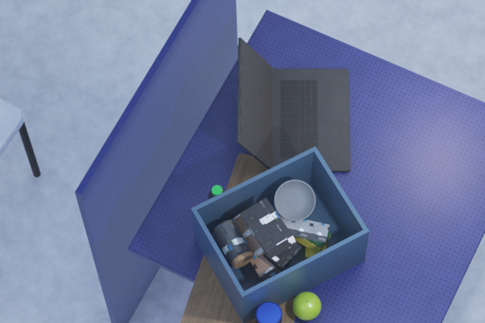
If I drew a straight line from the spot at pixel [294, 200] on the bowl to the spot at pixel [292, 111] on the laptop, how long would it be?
~1.2 feet
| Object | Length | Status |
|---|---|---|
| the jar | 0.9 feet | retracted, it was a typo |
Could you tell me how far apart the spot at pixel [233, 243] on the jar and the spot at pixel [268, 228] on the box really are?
Approximately 0.4 feet.
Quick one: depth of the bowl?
Its depth is about 14.2 feet.
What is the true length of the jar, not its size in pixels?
About 0.4 feet, I think.
